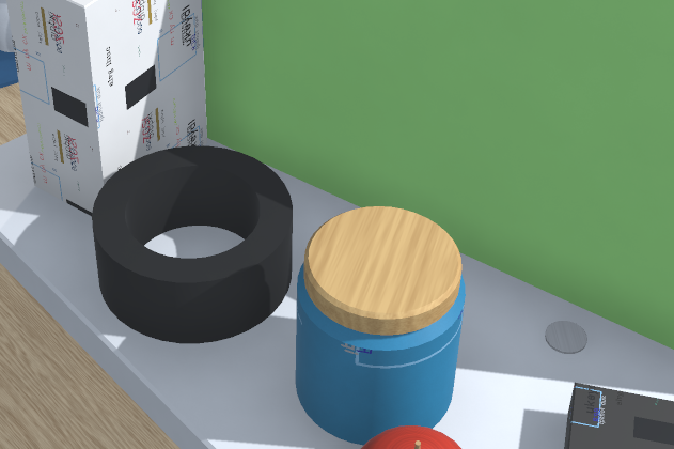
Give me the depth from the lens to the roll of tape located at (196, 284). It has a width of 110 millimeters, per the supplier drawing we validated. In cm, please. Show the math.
True size ≈ 11.0 cm (from the question)
Edges: (95, 244), (292, 244)
Apparent size = 292 − 95 = 197 px
Focal length ≈ 1320 px
Distance from the camera = focal length × true size ÷ apparent size = 1320 × 11.0 ÷ 197 = 73.7 cm
